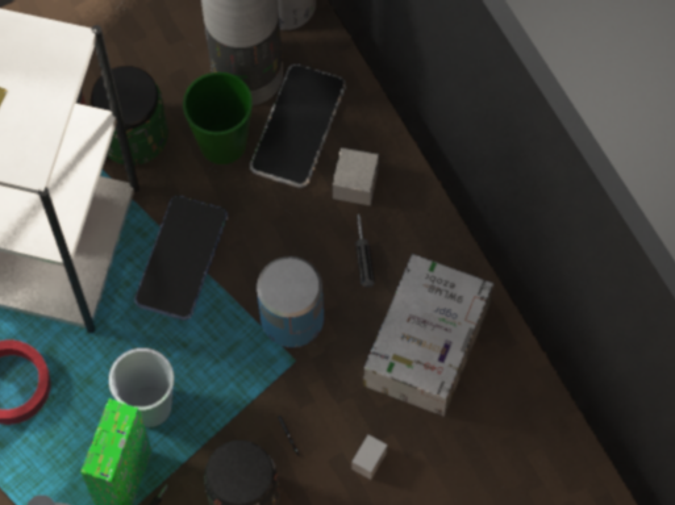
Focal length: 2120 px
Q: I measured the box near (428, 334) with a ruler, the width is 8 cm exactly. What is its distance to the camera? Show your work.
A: Actual size = 8.0 cm, as given
Edge pixels: (386, 317), (469, 351)
Size in pixels = √((469 − 386)² + (351 − 317)²) = 90 px
Depth = focal length × actual size ÷ size in pixels = 2120 × 8.0 ÷ 90 = 188.4 cm
